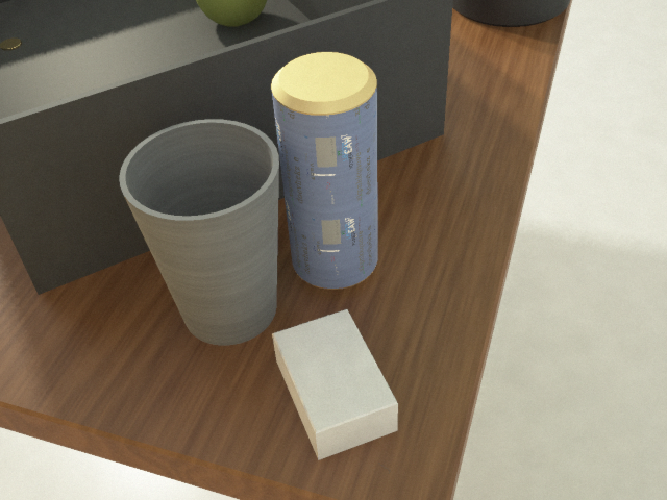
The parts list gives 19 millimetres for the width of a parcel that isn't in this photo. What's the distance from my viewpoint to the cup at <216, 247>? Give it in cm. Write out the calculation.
True size ≈ 7.0 cm
Edge pixels: (154, 259), (277, 200)
Apparent size = √((277 - 154)² + (259 - 200)²) = 136 px
Focal length ≈ 770 px
Distance from the camera = focal length × true size / apparent size = 770 × 7.0 / 136 = 39.6 cm
